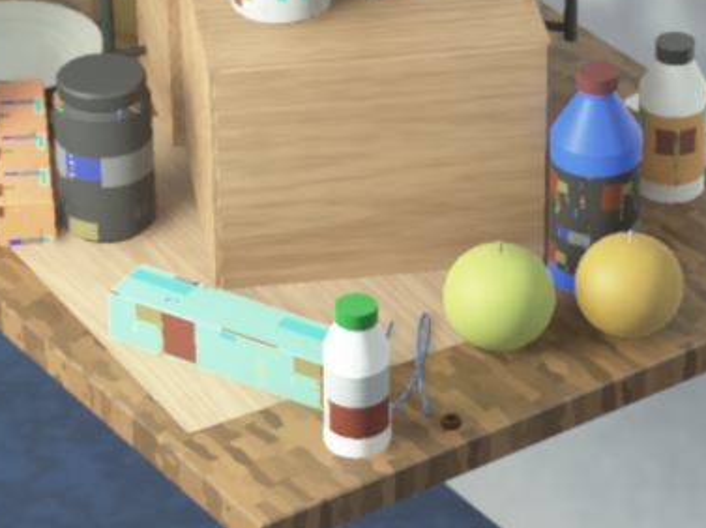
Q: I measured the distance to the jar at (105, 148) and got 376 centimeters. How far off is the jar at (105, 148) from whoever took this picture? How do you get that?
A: Depth = 376.0 cm (your figure)
No estimate is needed, so the answer is 376.0 cm.
